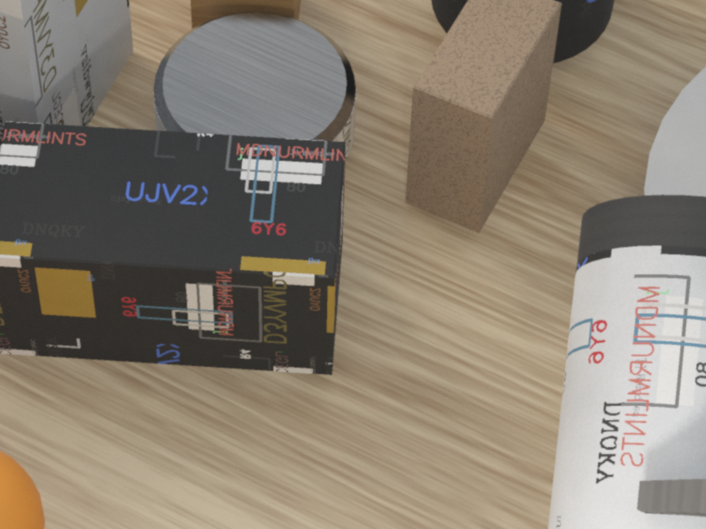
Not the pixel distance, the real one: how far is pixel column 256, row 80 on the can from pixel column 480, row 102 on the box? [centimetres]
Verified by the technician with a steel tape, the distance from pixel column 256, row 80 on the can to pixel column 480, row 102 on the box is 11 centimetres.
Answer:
11 centimetres
